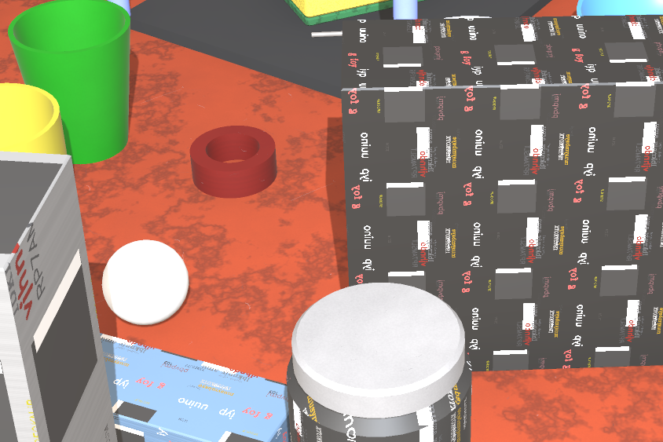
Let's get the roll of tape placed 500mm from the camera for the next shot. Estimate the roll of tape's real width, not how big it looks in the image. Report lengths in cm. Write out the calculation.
Depth ≈ 84.5 cm
Edge pixels: (190, 165), (276, 158)
Size in pixels = √((276 − 190)² + (165 − 158)²) = 86 px
Focal length ≈ 1440 px
Physical size = depth × size in pixels / focal length = 84.5 × 86 / 1440 = 5.0 cm
